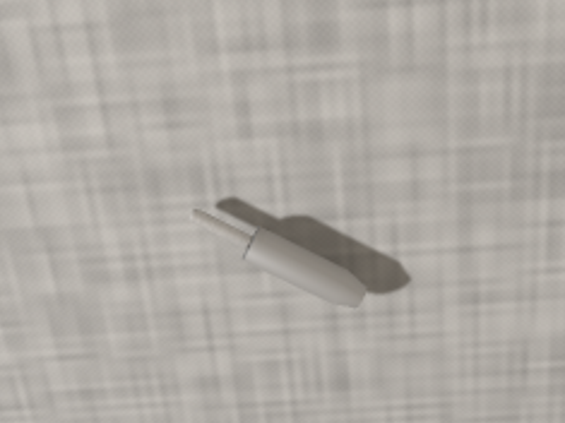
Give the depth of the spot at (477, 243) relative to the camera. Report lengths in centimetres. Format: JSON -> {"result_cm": 21.3}
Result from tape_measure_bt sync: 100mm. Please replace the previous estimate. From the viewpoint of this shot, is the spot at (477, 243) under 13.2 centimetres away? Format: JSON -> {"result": true}
